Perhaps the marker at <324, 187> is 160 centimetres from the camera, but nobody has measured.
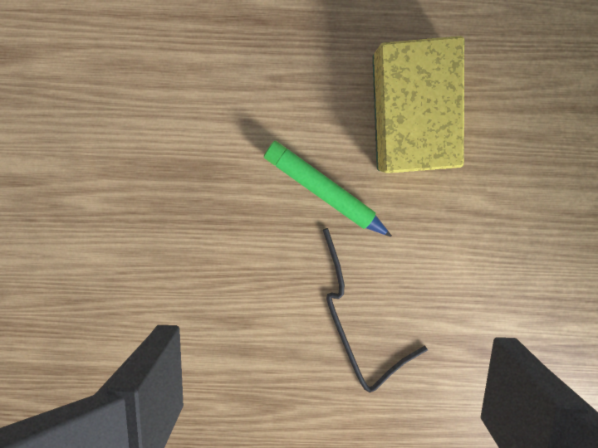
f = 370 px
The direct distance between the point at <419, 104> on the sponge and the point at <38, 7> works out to 30.4 centimetres.
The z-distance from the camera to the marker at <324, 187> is 29.8 centimetres.
